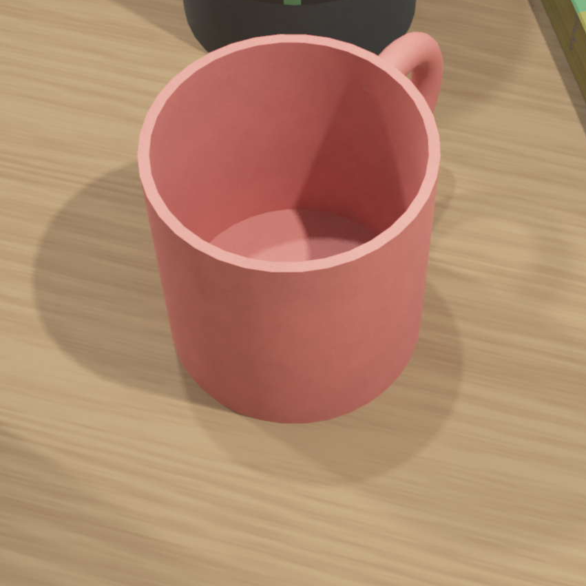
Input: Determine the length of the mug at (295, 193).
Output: 115 millimeters.
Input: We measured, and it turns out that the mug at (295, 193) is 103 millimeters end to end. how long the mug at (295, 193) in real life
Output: 103 millimeters.
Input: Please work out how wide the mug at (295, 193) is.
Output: 67 millimeters.
